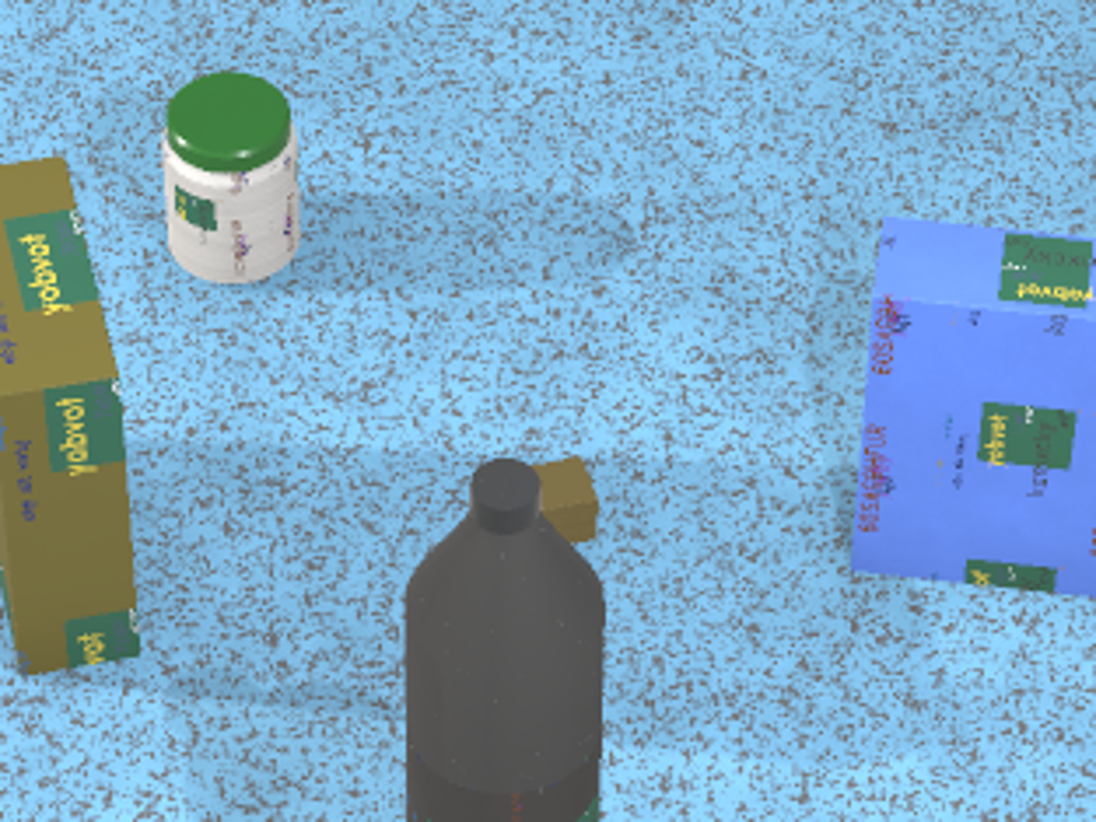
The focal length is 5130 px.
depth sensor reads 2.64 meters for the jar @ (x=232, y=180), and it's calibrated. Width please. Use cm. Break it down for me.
Depth = 264.0 cm (as stated)
Endpoints: (167, 181), (296, 175)
Span in pixels = √((296 - 167)² + (181 - 175)²) = 129 px
True span = depth · span in pixels / focal length = 264.0 · 129 / 5130 = 6.6 cm
